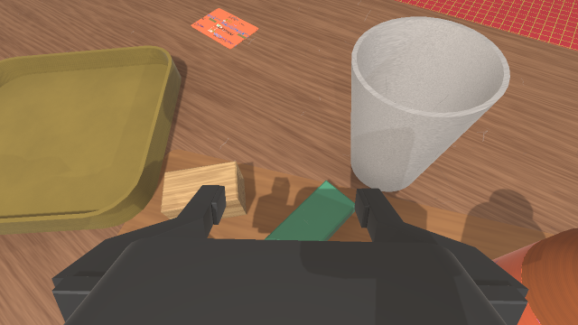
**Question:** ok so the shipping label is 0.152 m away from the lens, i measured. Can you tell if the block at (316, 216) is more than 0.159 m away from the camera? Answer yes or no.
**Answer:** Yes

